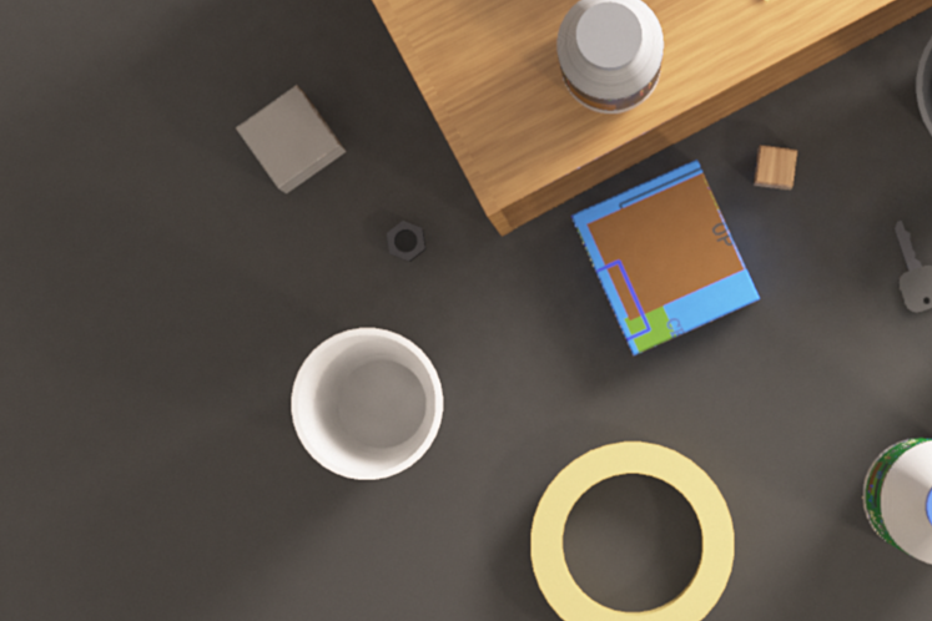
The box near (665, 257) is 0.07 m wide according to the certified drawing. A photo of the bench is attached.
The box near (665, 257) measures 0.07 m across.
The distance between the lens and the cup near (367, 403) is 1.58 m.
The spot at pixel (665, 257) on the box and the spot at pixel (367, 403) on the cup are 0.17 m apart.
